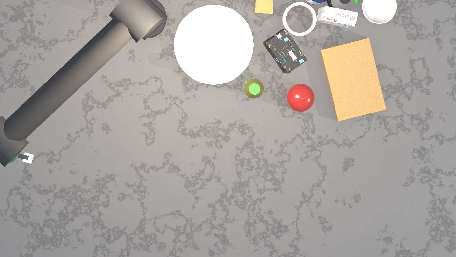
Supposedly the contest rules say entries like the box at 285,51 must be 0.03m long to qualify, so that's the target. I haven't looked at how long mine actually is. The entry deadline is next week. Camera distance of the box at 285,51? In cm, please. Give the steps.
Physical span ≈ 10.4 cm
Opposite edges: (273, 35), (296, 67)
Span in the image = √((296 − 273)² + (67 − 35)²) = 39 px
Focal length ≈ 1210 px
Distance = focal length × physical span / span in the image = 1210 × 10.4 / 39 = 322.7 cm
